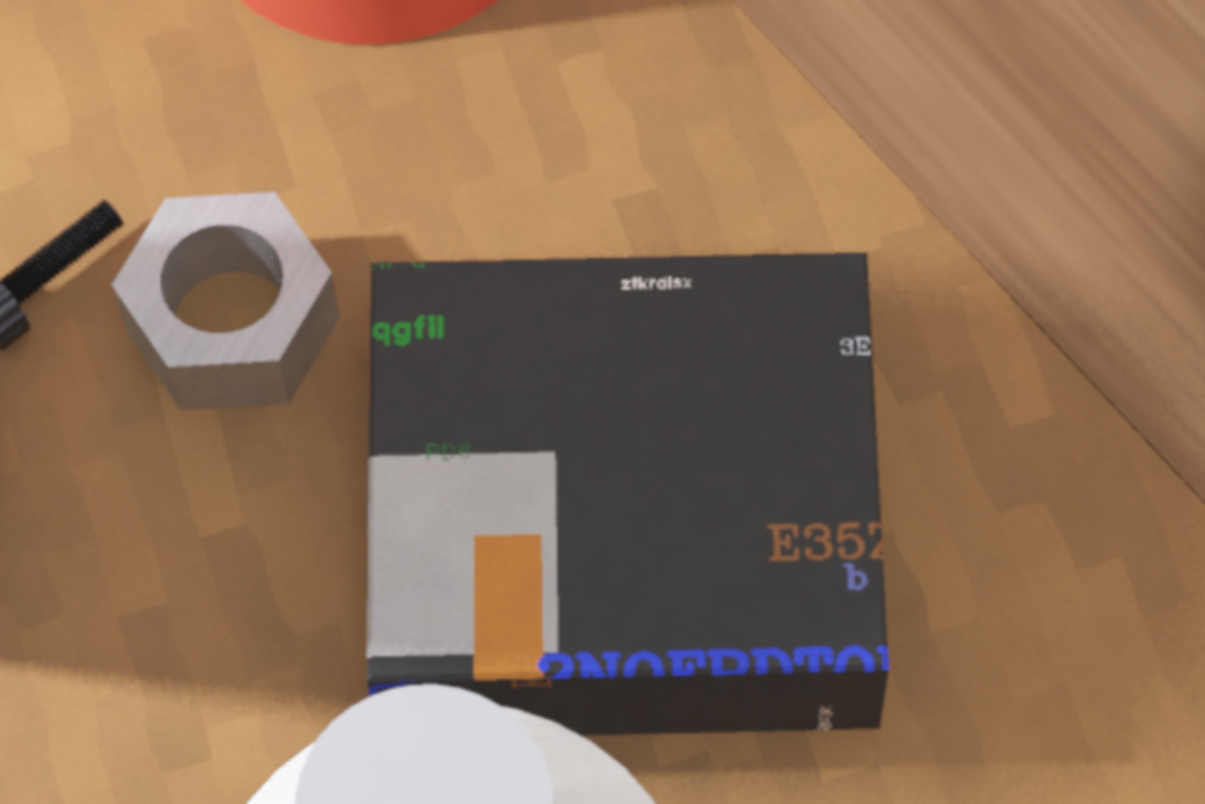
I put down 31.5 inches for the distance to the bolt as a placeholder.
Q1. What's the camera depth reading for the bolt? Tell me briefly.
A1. In camera coordinates, the bolt has a depth of 23.7 inches.

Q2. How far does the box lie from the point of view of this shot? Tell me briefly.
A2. Along the camera's viewing axis, the box is 22.3 inches out.

